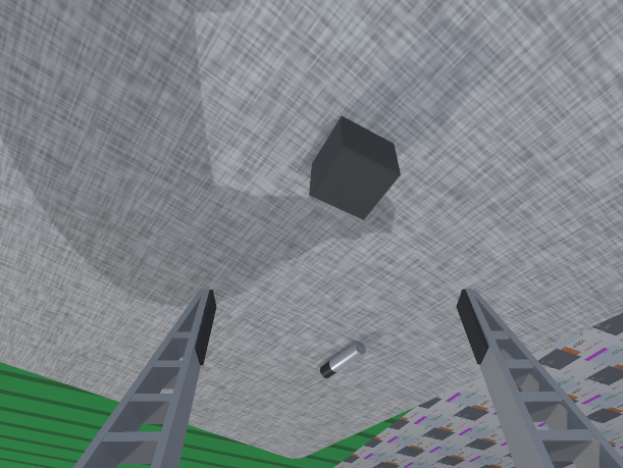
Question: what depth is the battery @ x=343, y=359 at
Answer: 29.7cm

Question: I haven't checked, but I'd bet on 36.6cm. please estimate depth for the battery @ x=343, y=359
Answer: 29.7cm

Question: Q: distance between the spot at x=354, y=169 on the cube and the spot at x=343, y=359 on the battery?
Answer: 17.7cm

